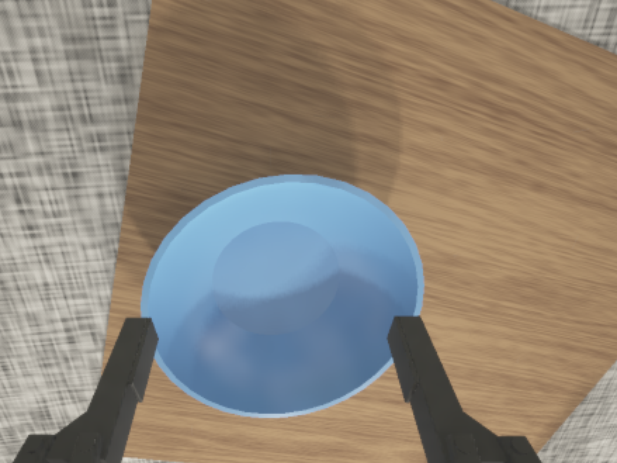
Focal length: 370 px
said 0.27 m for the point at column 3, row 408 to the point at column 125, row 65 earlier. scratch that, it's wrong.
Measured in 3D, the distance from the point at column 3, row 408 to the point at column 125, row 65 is 0.21 m.
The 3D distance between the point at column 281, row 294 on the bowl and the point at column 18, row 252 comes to 0.13 m.
